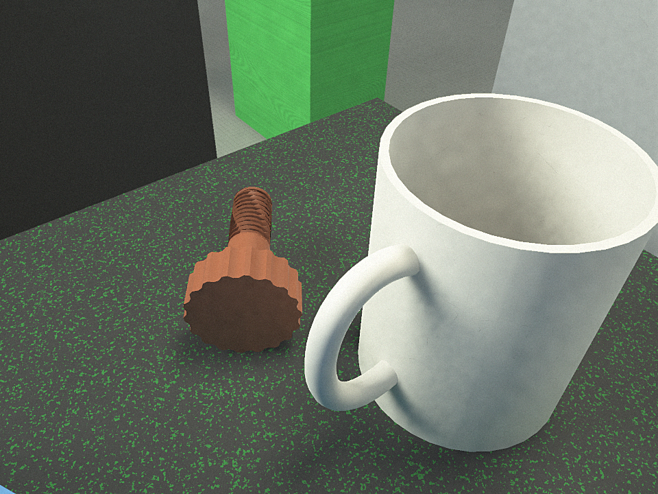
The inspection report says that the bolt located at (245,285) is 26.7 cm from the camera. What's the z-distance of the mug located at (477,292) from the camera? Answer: It's 19.5 cm away.
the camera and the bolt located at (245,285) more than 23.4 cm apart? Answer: Yep.
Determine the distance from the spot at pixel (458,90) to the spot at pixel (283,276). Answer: It comes to 259 cm.
